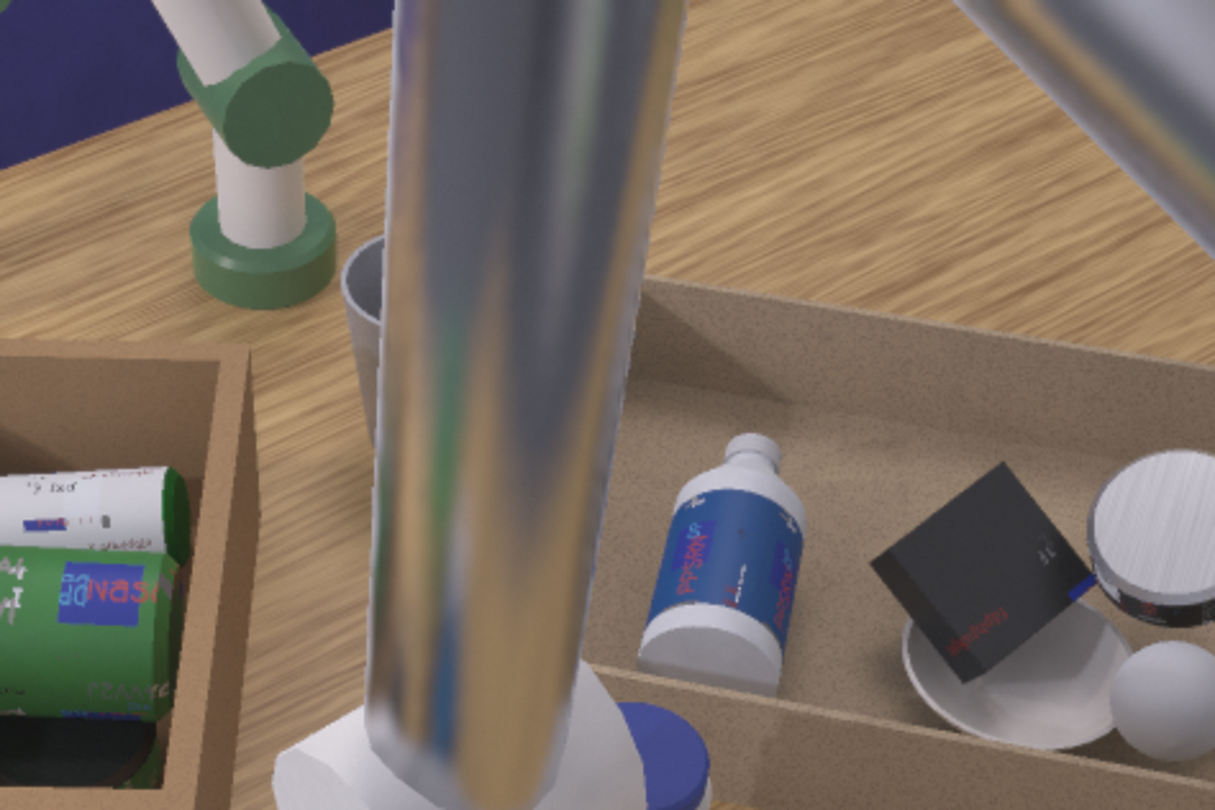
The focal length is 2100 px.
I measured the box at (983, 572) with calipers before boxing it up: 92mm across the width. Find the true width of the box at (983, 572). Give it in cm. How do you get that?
True span ≈ 9.2 cm (your figure)
No estimate is needed, so the answer is 9.2 cm.
